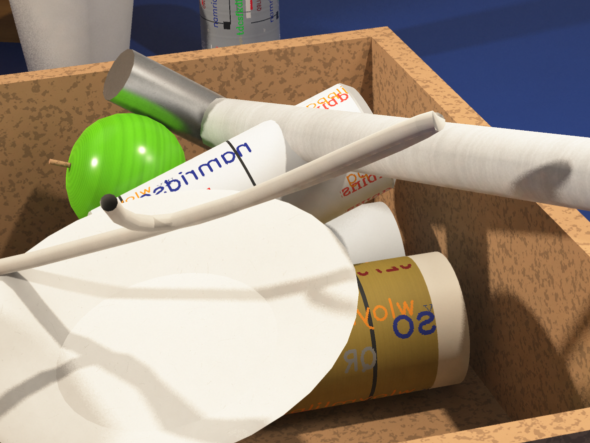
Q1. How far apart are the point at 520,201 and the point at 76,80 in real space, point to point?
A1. Straight line: 0.254 meters.

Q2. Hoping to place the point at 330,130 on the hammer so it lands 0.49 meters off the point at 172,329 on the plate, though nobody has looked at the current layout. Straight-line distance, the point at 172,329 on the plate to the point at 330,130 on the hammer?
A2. Around 0.106 meters.

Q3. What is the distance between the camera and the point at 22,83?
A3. Around 0.893 meters.

